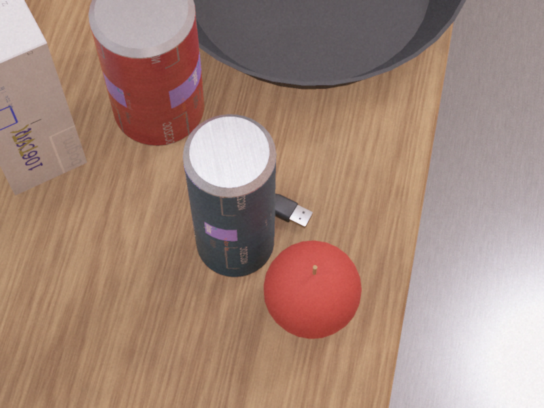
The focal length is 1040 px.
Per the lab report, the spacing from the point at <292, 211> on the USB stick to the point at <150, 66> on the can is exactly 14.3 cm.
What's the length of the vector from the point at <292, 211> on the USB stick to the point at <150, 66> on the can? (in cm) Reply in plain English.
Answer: The 3D distance between the point at <292, 211> on the USB stick and the point at <150, 66> on the can comes to 14.3 cm.
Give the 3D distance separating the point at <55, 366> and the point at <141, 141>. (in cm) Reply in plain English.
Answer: The vector from the point at <55, 366> to the point at <141, 141> has a length of 16.8 cm.
